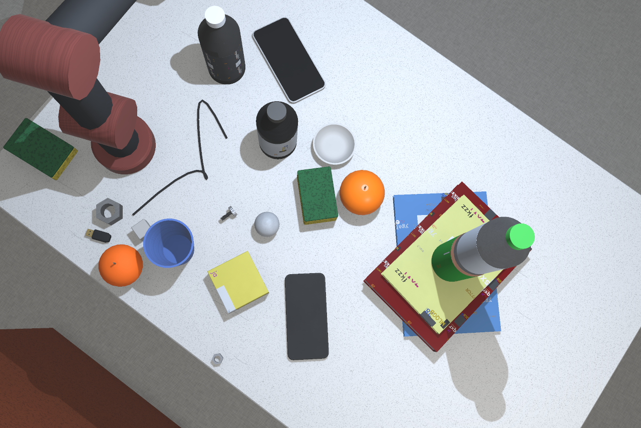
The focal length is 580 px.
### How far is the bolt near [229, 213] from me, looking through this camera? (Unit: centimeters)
Estimated at 98.7 centimetres.

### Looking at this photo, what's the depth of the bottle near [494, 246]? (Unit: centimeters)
Somewhere near 70.5 centimetres.

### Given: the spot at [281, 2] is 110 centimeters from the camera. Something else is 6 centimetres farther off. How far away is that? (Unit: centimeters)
That would be 116 centimetres.

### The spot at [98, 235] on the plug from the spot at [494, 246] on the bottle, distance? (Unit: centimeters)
I get 65.6 centimetres.

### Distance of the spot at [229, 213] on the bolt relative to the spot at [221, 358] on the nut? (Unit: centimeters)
24.7 centimetres

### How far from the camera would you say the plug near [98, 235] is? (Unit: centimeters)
The camera is 98.9 centimetres from the plug near [98, 235].

